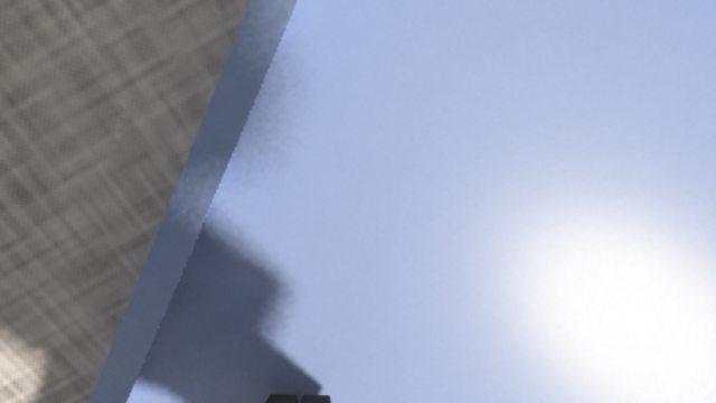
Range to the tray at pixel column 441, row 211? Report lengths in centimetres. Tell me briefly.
Somewhere near 10 centimeters.

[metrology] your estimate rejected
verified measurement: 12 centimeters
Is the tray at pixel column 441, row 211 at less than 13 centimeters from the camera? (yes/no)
Yes

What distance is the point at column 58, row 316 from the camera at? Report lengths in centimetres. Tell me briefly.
12.2 centimeters from the camera.

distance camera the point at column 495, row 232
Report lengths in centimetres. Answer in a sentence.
That's 12.3 centimeters.

